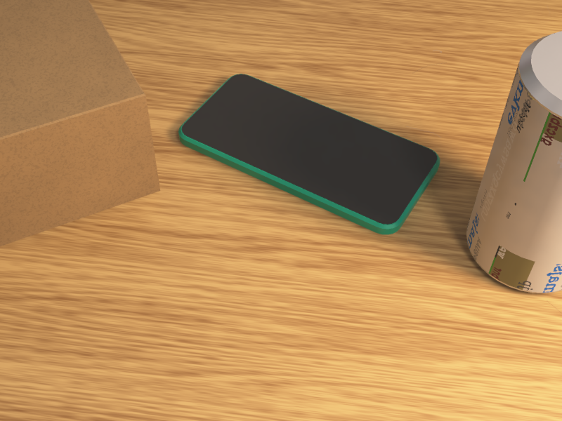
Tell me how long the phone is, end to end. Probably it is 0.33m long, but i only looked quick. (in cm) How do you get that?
Depth ≈ 45.4 cm
Edges: (205, 101), (419, 198)
Span in the image = √((419 - 205)² + (198 - 101)²) = 235 px
Focal length ≈ 770 px
True span = depth · span in the image / focal length = 45.4 · 235 / 770 = 13.9 cm
